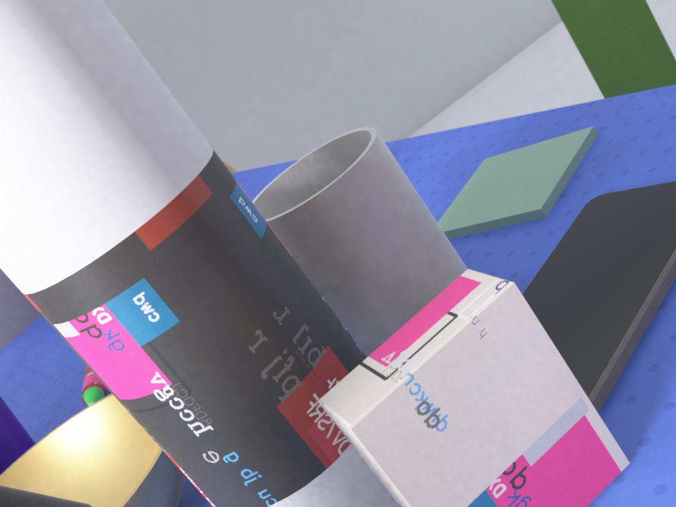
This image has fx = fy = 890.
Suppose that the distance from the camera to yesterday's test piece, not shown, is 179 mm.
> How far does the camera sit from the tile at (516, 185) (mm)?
It's about 533 millimeters away.
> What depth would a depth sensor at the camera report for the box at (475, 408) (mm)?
Roughly 275 millimeters.
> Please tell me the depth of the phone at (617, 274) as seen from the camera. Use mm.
It's 386 millimeters away.
